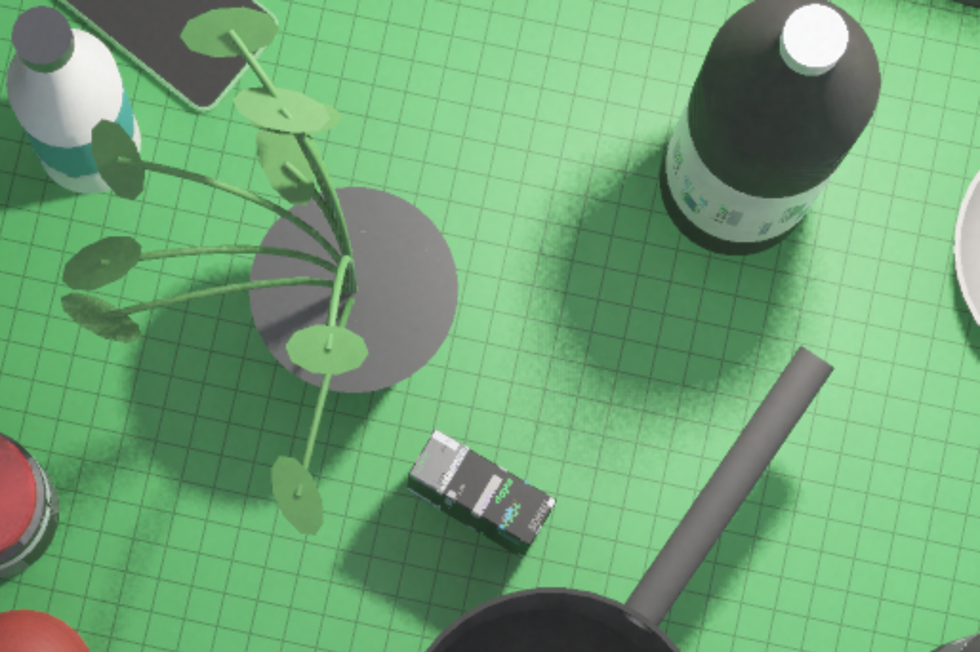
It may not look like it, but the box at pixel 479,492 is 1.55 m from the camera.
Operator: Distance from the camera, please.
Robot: 1.55 m.
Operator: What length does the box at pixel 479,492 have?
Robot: 0.08 m.
